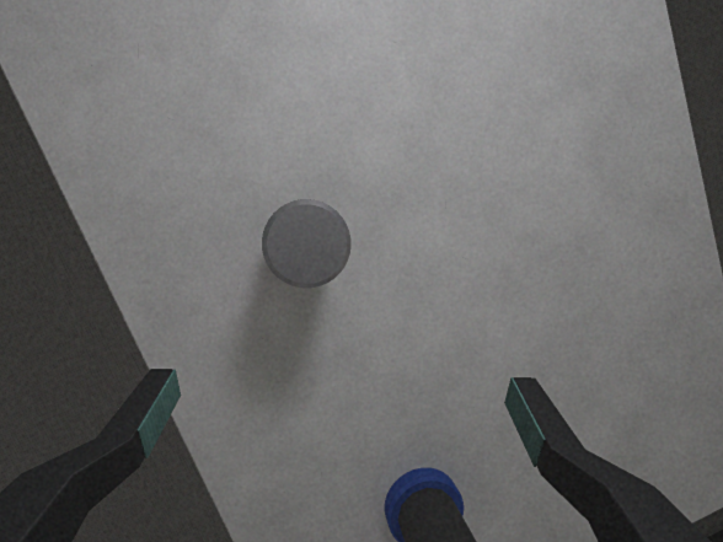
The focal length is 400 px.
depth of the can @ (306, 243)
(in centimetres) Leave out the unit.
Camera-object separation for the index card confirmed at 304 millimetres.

29.2

